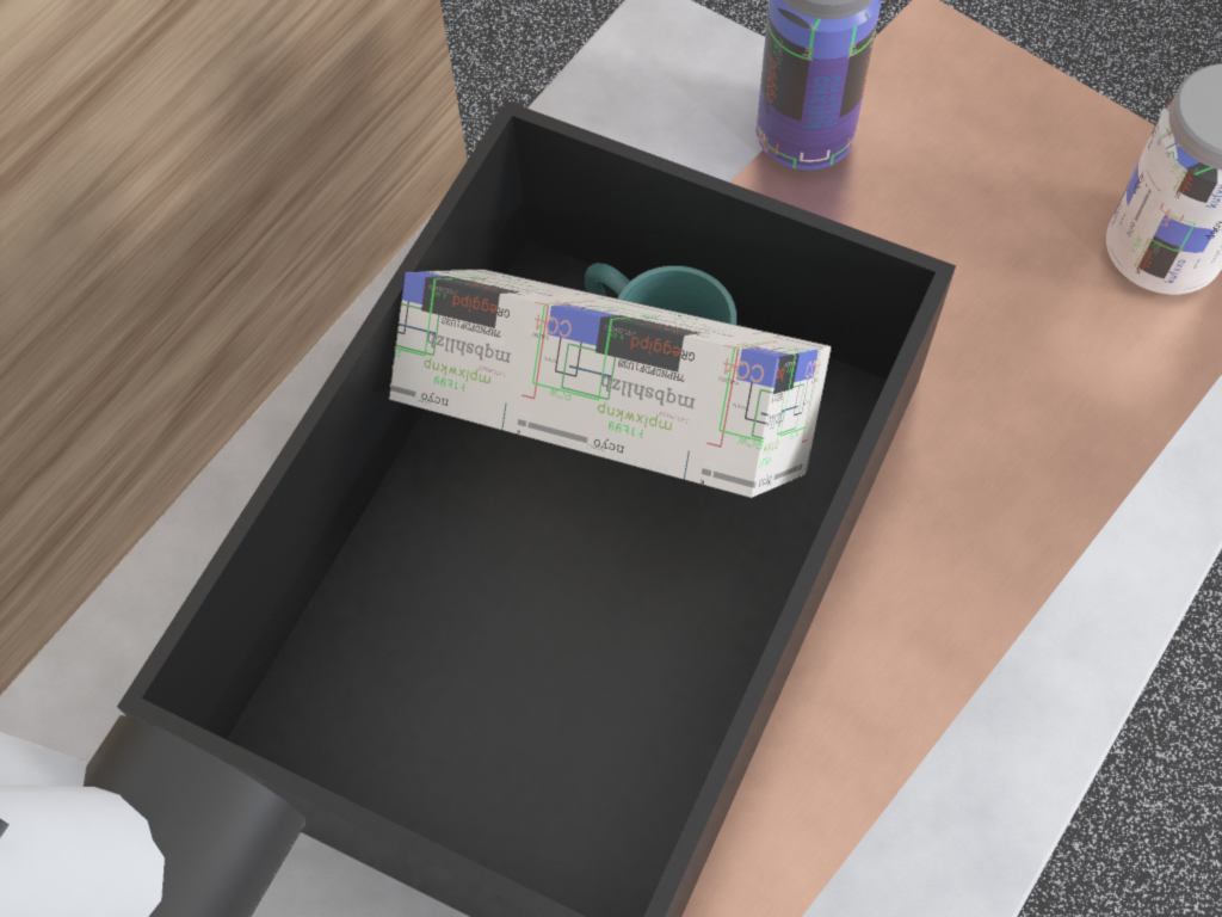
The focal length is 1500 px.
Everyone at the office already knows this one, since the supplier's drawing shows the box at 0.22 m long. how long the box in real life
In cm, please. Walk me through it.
Physical size ~ 22.0 cm (your figure)
So the length is 22.0 cm.
